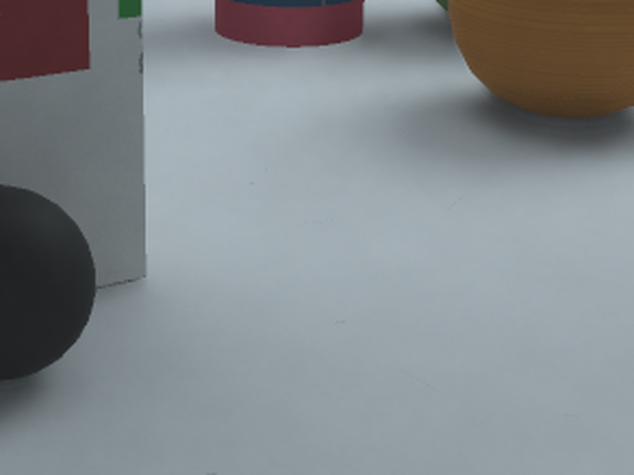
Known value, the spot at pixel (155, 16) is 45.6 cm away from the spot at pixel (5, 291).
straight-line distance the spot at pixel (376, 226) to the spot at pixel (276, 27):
25.2 cm.
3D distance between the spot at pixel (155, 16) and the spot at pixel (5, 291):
45.6 cm.
